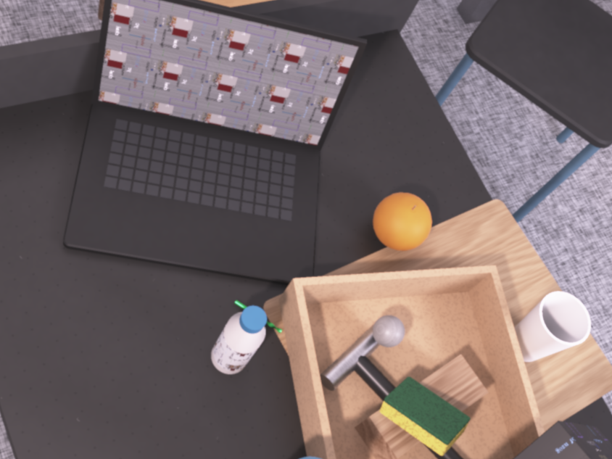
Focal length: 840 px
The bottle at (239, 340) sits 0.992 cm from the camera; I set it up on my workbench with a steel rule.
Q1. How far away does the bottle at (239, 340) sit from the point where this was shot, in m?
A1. About 0.992 meters, going by the photo. Is 0.992 cm a typo?

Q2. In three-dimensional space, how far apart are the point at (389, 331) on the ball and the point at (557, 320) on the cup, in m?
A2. The distance is about 0.267 meters.

